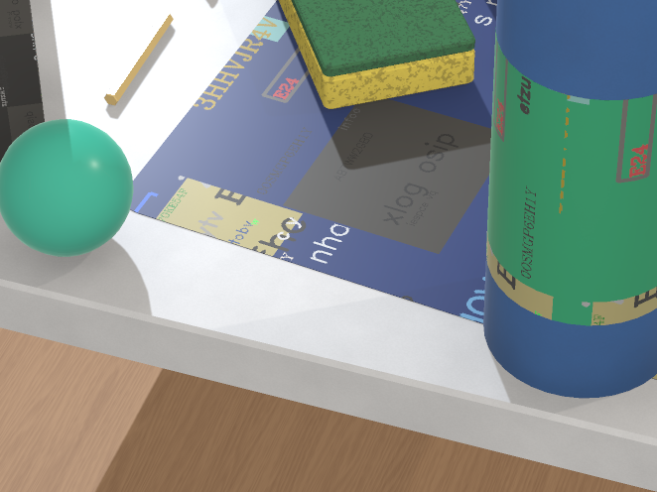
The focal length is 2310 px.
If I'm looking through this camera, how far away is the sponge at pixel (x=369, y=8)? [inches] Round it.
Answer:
41 inches
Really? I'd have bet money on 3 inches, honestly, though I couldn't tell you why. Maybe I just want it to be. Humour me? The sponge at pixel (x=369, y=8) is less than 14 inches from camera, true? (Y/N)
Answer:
N
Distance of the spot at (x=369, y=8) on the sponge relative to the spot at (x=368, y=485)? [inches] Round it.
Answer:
38 inches
